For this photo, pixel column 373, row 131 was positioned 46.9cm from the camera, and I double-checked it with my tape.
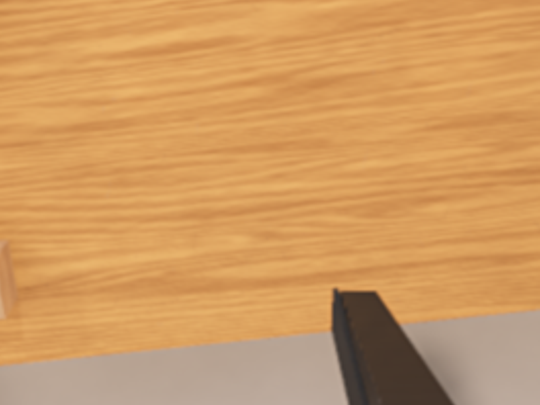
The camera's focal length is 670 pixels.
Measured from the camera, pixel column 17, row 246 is 49.2cm away.
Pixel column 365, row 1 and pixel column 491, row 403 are 52.3cm apart.
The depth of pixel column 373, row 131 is 46.9cm.
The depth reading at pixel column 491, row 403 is 77.7cm.
